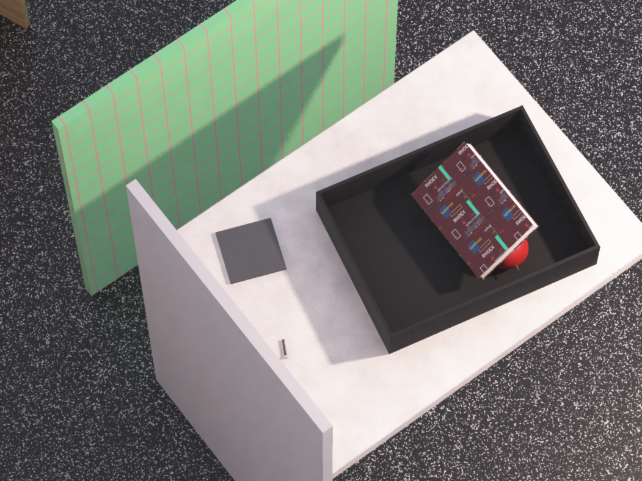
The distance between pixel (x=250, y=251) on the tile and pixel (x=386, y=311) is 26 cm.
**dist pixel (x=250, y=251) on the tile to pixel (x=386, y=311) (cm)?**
Based on your figure, 26 cm.

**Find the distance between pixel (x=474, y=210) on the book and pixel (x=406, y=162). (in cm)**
I get 17 cm.

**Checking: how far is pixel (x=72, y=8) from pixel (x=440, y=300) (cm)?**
It comes to 132 cm.

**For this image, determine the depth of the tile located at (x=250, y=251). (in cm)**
493 cm from the camera.

